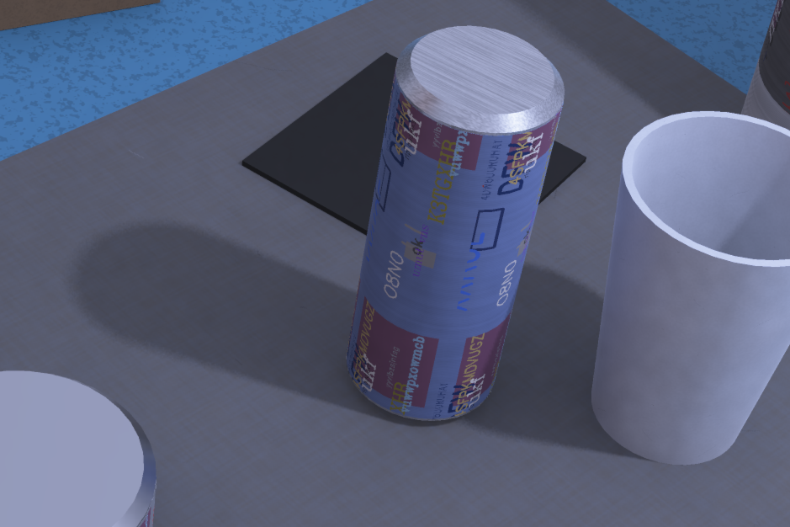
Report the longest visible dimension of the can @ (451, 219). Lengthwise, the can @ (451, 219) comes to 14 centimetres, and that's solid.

14 centimetres

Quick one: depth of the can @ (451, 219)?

62.7 centimetres

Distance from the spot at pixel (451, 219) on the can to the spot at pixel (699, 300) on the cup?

8.4 centimetres

